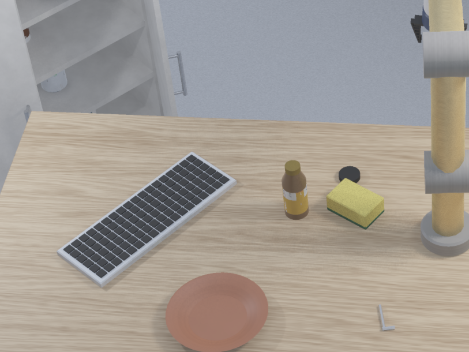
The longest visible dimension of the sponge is 11 centimetres.
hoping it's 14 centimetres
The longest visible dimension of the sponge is 11 centimetres.
